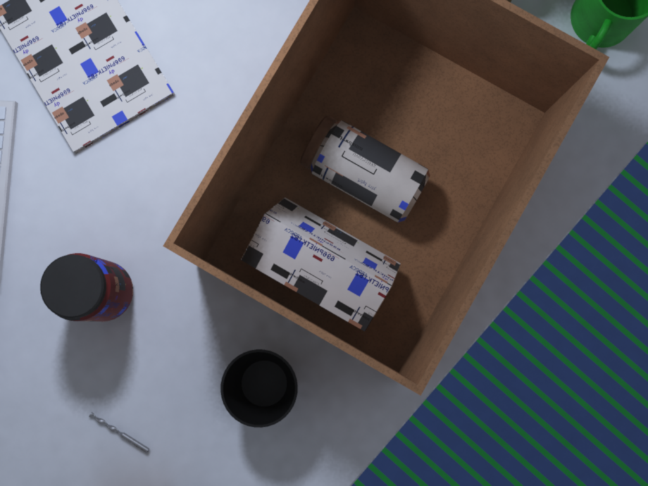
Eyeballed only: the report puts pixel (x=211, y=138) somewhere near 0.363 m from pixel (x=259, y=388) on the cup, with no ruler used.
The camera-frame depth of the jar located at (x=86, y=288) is 0.927 m.
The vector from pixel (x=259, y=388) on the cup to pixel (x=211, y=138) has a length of 0.326 m.
